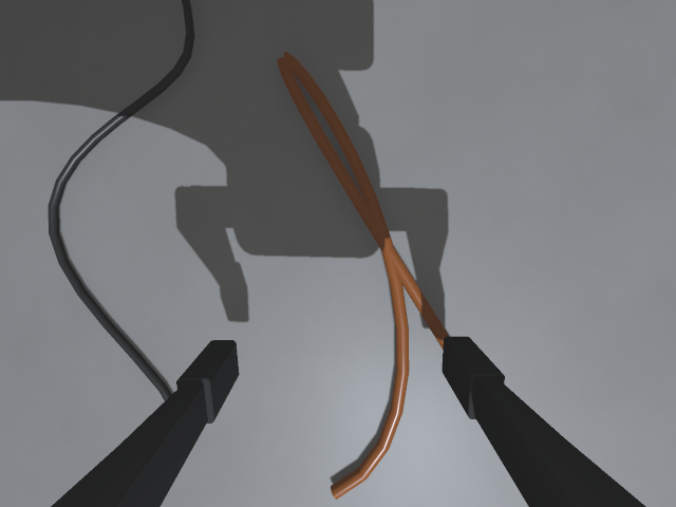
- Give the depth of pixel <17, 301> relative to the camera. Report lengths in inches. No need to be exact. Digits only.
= 6
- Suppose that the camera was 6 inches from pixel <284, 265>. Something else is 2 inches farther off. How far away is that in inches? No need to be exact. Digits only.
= 8
